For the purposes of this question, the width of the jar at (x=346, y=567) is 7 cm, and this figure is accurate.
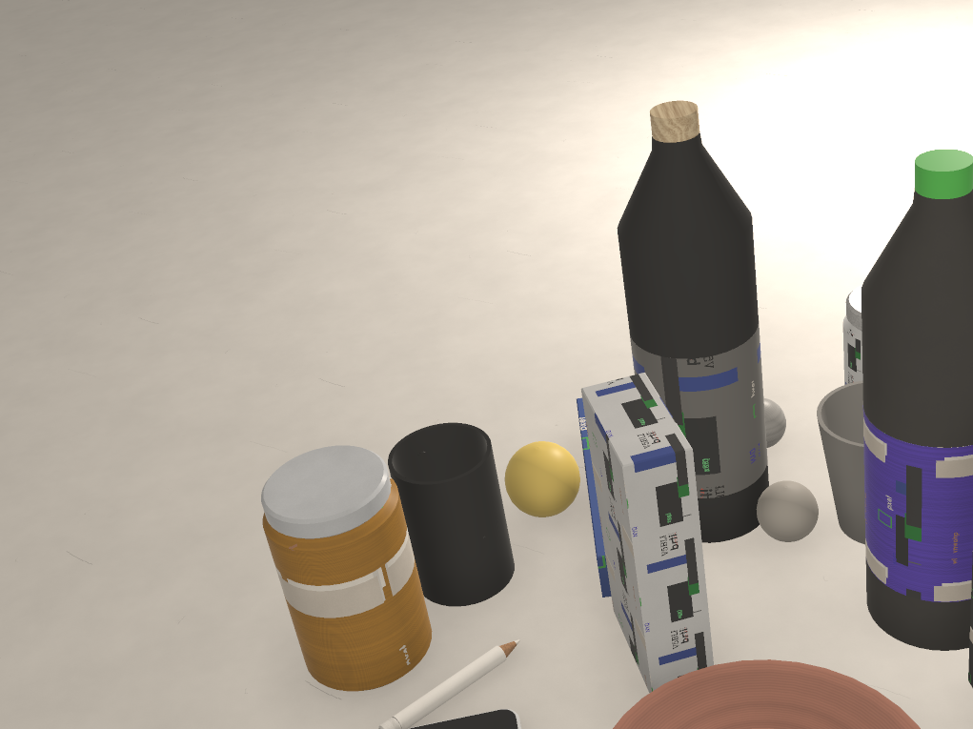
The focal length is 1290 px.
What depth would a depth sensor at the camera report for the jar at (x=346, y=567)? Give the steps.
Actual size = 7.0 cm (from the question)
Endpoints: (282, 588), (412, 548)
Size in the image = sqrt((412 - 282)^2 + (588 - 548)^2) = 136 px
Depth = focal length * actual size / size in the image = 1290 * 7.0 / 136 = 66.4 cm
